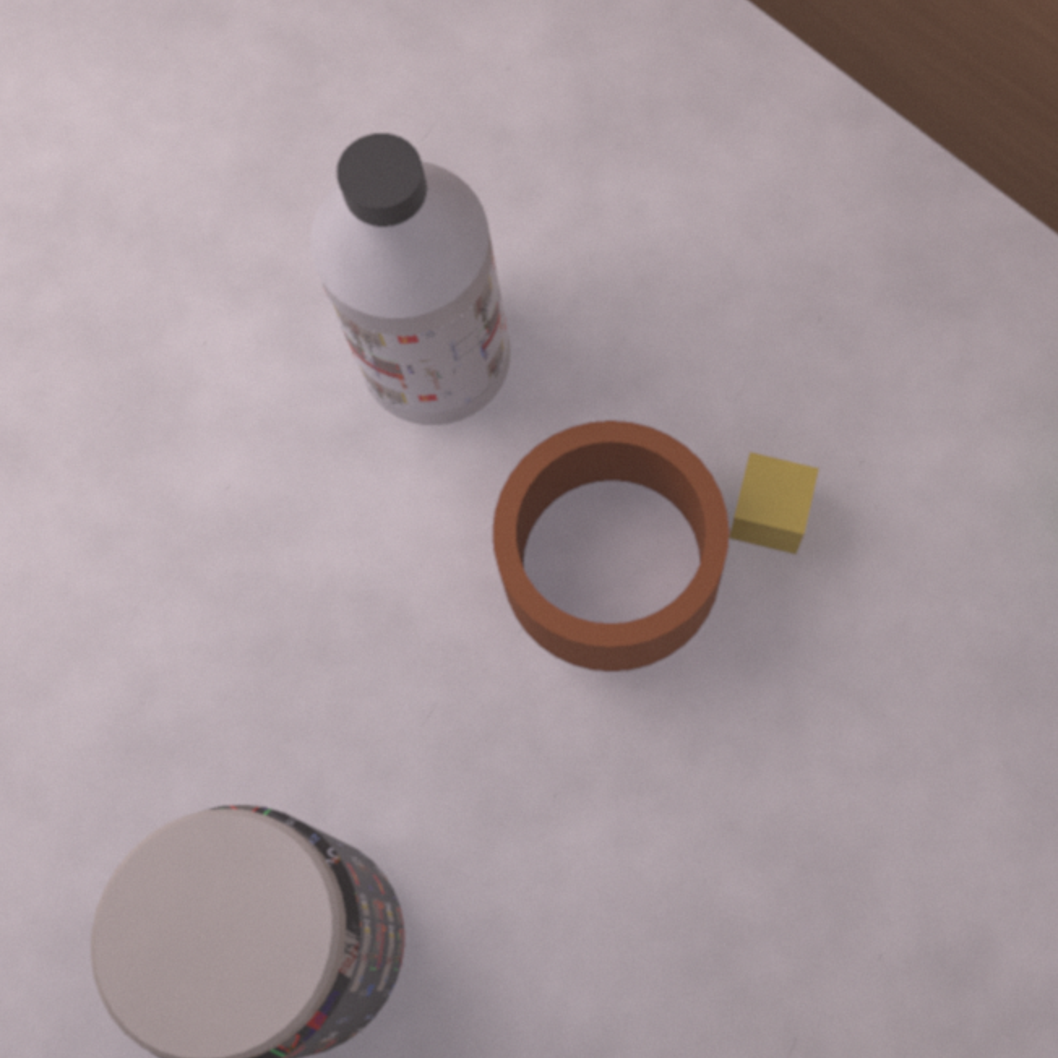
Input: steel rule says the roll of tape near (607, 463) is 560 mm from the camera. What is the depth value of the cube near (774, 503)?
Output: Depth: 549 mm.
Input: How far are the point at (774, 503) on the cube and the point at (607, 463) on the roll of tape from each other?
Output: It comes to 67 mm.
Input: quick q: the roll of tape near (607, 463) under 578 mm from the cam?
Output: yes
